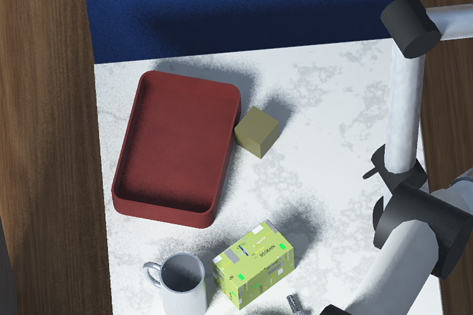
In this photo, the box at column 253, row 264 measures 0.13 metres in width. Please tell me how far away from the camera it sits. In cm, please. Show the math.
Real span: about 13.0 cm (as stated)
Opposite edges: (220, 289), (285, 240)
Span in pixels = sqrt((285 - 220)^2 + (289 - 240)^2) = 81 px
Focal length: about 3640 px
Distance = focal length * real span / span in pixels = 3640 * 13.0 / 81 = 584.2 cm
